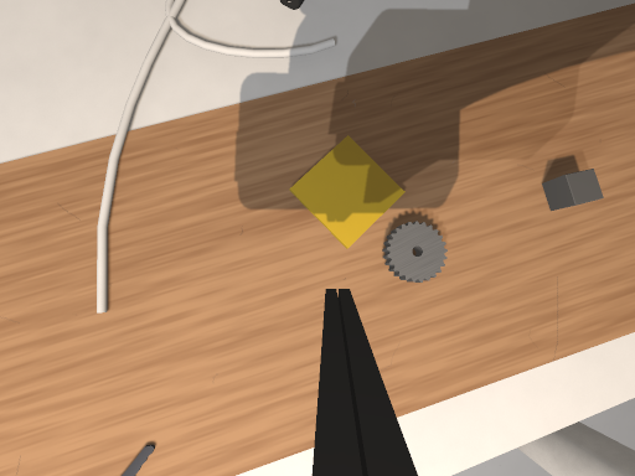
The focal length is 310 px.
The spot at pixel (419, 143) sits 24 cm from the camera.
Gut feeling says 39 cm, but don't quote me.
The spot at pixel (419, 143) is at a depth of 24 cm.
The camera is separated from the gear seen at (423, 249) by 21 cm.
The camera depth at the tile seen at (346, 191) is 22 cm.
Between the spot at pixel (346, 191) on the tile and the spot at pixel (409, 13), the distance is 16 cm.
